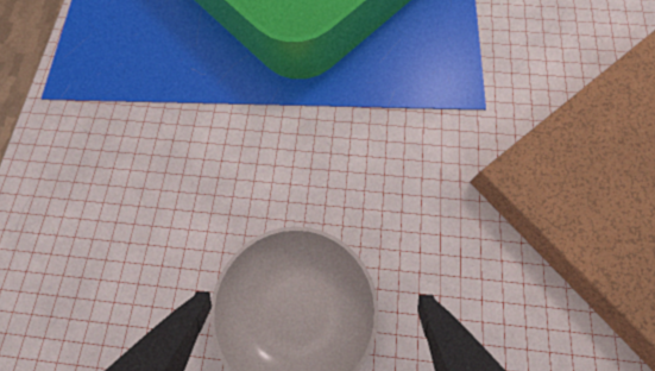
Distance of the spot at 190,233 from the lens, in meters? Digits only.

0.307

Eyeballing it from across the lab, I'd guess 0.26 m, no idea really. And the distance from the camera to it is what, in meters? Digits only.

0.307

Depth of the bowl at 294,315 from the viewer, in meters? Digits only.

0.282

